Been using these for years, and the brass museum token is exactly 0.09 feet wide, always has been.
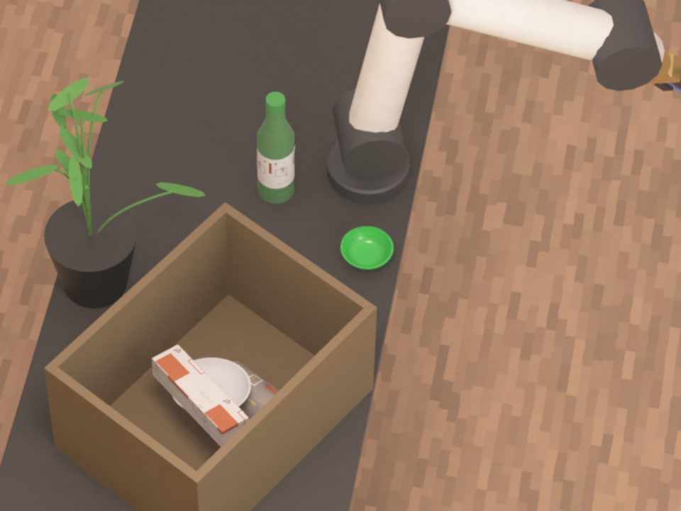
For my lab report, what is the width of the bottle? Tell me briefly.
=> roughly 0.2 feet
